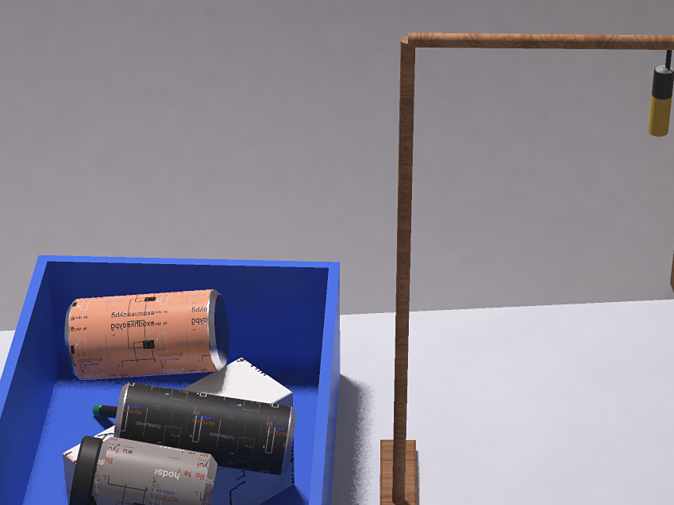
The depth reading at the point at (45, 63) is 3.75 m.
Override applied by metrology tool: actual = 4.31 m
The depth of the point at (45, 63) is 4.31 m.
